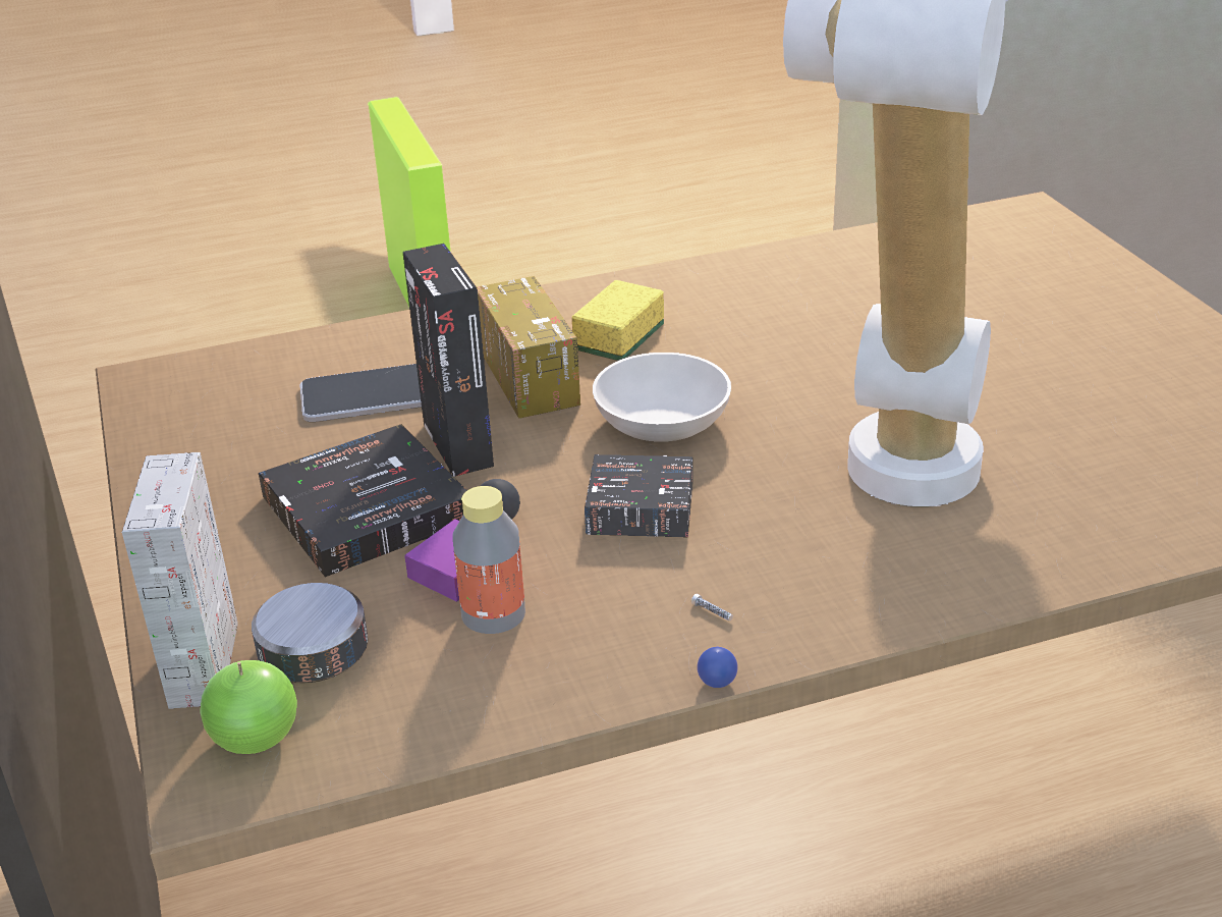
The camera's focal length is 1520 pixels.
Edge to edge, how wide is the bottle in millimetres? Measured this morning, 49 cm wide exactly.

That 49 cm doesn't fit this picture. I'd estimate 49mm.

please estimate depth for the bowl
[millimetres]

1461mm.

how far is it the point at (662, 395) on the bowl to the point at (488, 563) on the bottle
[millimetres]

370mm.

